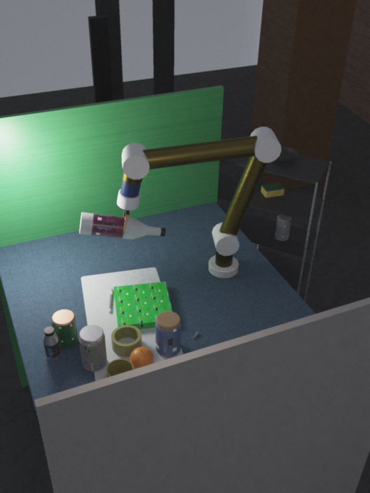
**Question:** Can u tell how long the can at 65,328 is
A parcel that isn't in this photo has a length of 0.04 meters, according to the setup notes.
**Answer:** 0.12 meters.

